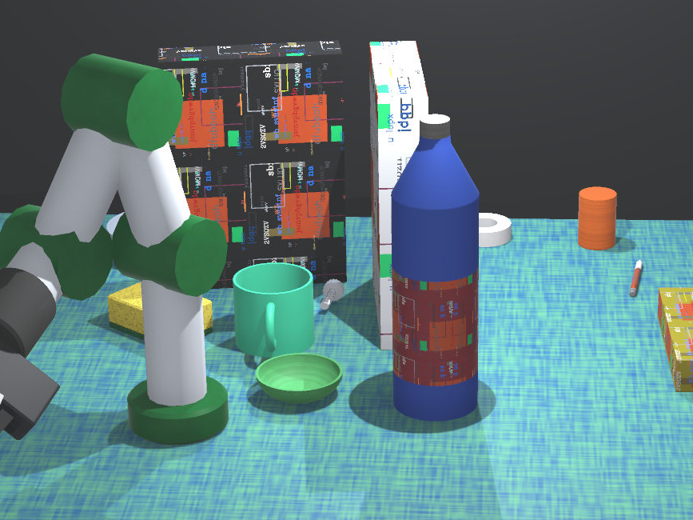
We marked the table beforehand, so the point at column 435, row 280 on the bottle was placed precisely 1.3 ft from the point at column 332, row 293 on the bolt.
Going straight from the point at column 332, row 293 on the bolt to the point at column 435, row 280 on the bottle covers 1.3 ft.
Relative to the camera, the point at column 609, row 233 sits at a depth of 9.8 ft.
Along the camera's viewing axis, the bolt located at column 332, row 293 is 9.3 ft out.
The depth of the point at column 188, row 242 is 7.8 ft.
